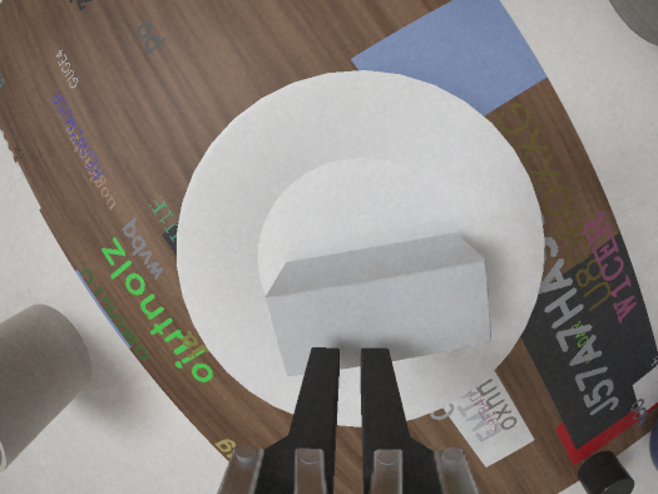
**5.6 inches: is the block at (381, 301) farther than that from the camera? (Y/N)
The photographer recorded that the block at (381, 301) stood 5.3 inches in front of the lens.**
N.

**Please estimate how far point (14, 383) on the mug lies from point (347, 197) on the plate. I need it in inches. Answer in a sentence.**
Measured point to point, point (14, 383) on the mug and point (347, 197) on the plate are 7.2 inches apart.

